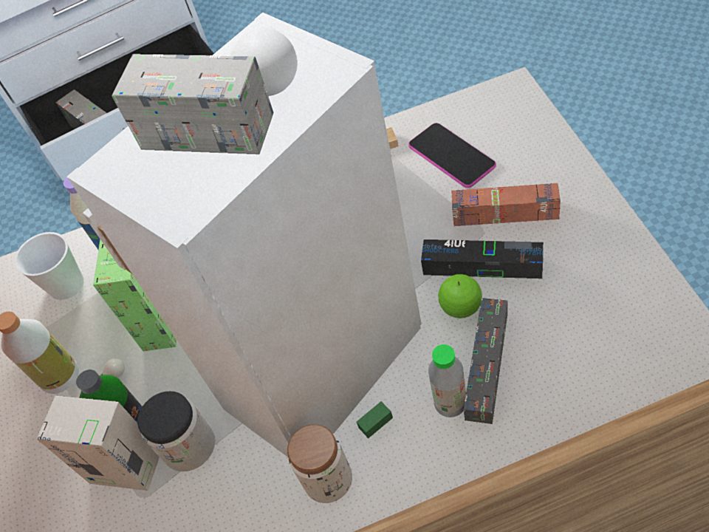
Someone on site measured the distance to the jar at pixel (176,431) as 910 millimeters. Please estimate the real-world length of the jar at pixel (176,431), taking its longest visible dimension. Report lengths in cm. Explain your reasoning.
Depth = 91.0 cm (given)
Opposite edges: (148, 399), (205, 461)
Size in the image = sqrt((205 - 148)^2 + (461 - 399)^2) = 84 px
Focal length ≈ 810 px
True size = depth * size in the image / focal length = 91.0 * 84 / 810 = 9.4 cm
